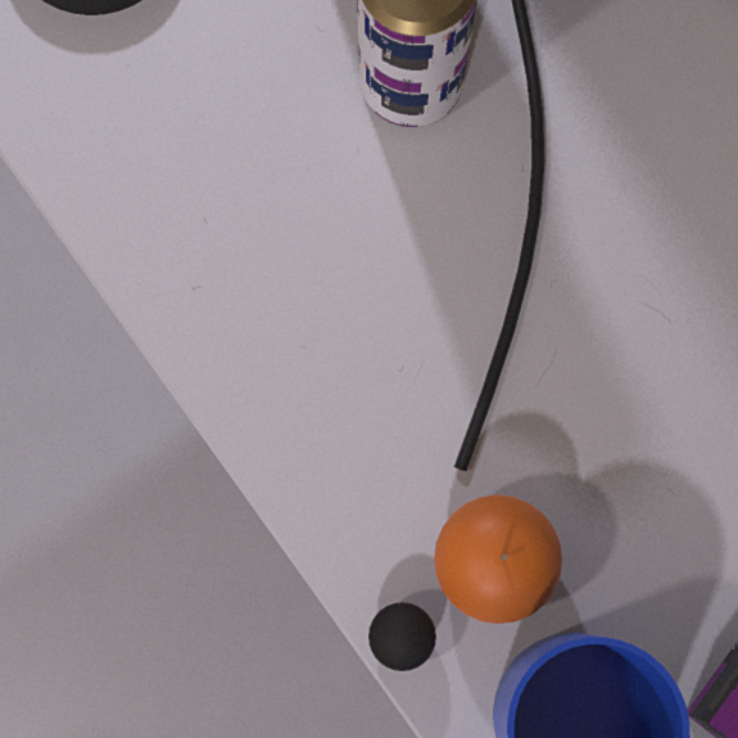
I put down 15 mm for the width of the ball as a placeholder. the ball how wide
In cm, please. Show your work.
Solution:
Distance from the camera: about 69.6 cm
Edge pixels: (369, 636), (435, 636)
Size in the image = 435 - 369 = 66 px
Focal length: about 1490 px
True size = distance from the camera * size in the image / focal length = 69.6 * 66 / 1490 = 3.1 cm
